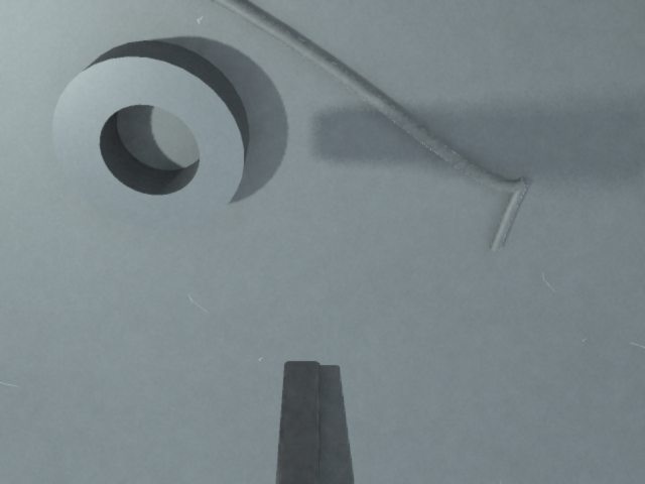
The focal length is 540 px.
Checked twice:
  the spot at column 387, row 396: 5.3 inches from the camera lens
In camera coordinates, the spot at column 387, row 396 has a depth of 5.3 inches.
